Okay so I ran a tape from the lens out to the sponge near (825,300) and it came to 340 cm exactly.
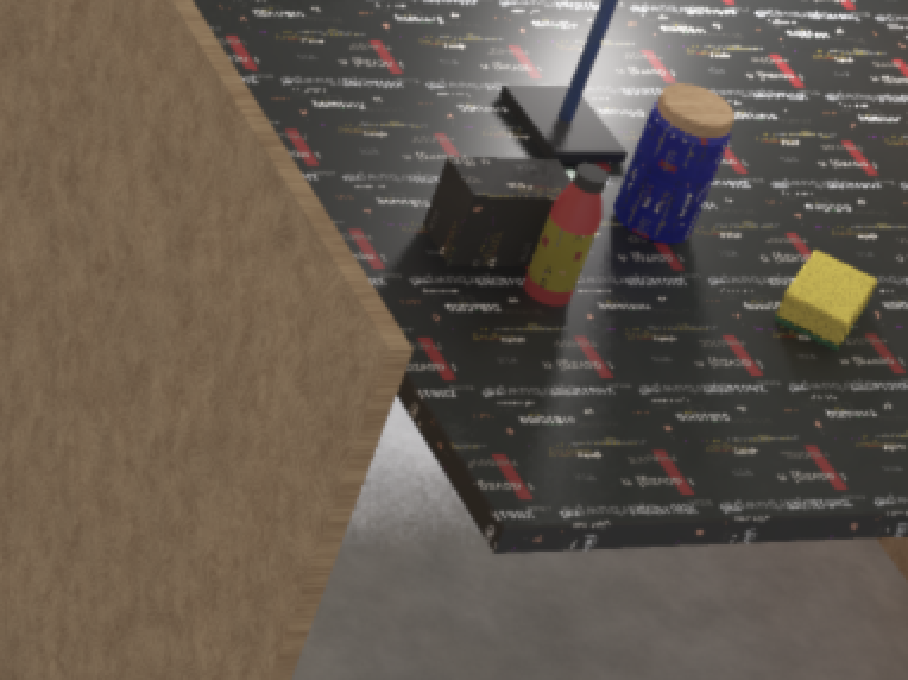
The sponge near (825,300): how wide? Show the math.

Depth ≈ 340.0 cm, as given
Endpoints: (793, 283), (859, 316)
Size in pixels = sqrt((859 - 793)^2 + (316 - 283)^2) = 74 px
Focal length ≈ 3570 px
Physical size = depth * size in pixels / focal length = 340.0 * 74 / 3570 = 7.0 cm
